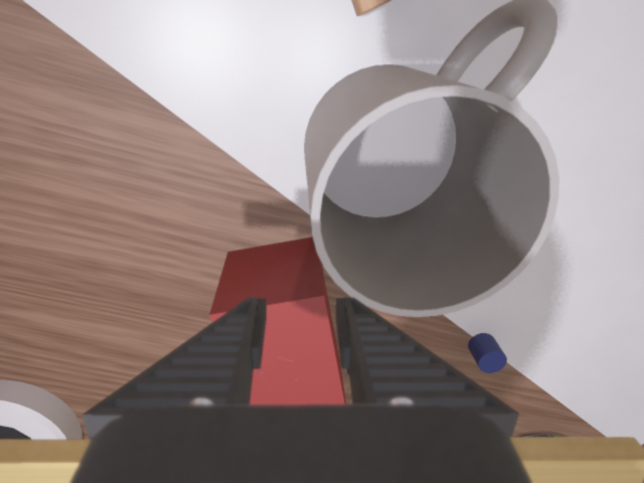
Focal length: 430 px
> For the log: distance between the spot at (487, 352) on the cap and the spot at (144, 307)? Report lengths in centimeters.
about 22 cm
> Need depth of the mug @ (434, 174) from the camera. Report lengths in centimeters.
about 24 cm
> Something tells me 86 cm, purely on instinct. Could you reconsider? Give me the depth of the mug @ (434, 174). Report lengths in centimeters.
about 24 cm
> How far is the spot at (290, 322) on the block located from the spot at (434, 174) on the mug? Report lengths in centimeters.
about 11 cm
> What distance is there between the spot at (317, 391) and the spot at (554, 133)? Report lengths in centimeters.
about 19 cm
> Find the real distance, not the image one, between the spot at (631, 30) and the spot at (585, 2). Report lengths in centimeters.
about 3 cm
